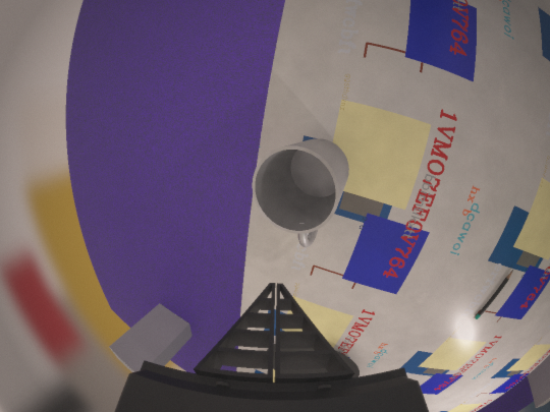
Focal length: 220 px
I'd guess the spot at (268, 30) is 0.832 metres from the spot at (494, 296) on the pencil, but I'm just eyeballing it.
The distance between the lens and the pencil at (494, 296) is 0.228 metres.
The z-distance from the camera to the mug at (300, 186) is 0.308 metres.
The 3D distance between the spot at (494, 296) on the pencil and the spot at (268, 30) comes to 1.404 metres.
